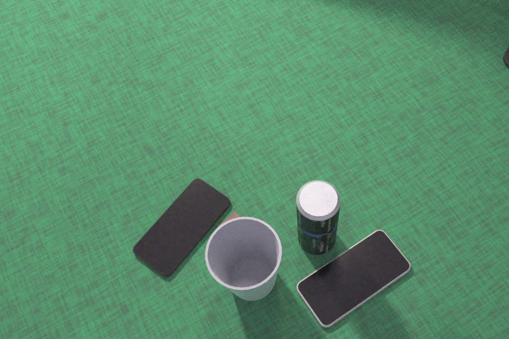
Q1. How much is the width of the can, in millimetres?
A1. It measures about 49 mm.

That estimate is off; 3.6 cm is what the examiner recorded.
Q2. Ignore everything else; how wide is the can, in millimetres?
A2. 36 mm

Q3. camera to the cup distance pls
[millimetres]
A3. The depth is 528 mm.

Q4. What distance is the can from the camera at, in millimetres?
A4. Depth: 445 mm.

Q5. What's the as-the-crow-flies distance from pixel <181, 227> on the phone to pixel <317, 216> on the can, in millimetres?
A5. It comes to 170 mm.

